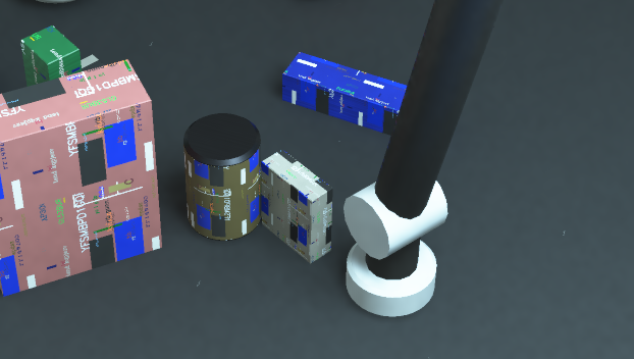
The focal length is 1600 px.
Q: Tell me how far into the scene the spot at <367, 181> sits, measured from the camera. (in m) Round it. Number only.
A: 1.6
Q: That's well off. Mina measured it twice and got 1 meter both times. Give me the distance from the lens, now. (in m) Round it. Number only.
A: 1
